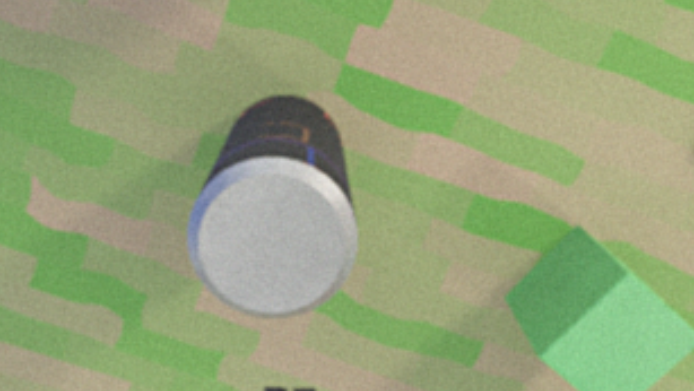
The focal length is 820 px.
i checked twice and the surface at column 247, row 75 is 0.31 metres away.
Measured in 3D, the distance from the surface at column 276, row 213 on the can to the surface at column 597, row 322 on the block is 0.13 metres.
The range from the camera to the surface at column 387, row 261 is 0.33 metres.
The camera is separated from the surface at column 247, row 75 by 0.31 metres.
